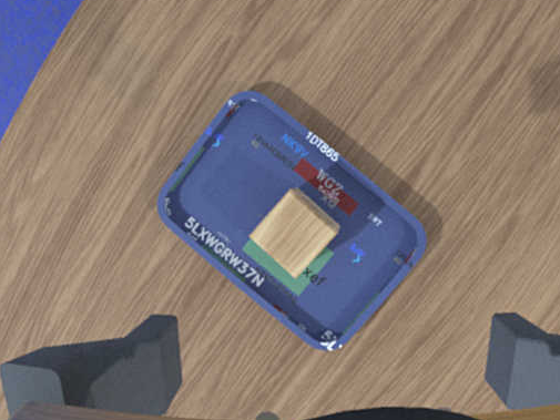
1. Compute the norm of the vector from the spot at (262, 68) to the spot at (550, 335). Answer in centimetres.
22.7 cm
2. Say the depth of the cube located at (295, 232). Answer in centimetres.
25.2 cm
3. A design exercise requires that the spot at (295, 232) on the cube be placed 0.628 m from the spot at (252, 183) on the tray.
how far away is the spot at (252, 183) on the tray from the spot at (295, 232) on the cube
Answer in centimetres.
5.2 cm
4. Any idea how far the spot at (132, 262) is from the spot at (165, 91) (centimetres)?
11.3 cm
